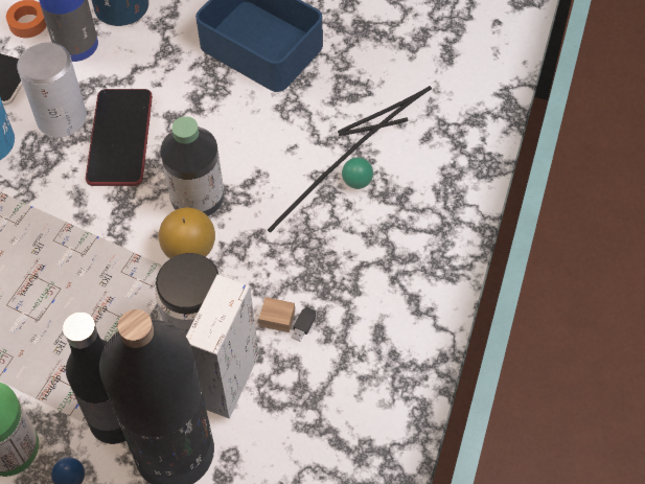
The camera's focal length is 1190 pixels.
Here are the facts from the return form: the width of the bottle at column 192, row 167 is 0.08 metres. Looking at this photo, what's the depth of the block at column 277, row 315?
It's 1.7 metres away.
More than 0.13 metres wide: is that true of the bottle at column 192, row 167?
No
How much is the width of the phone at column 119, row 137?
0.09 metres
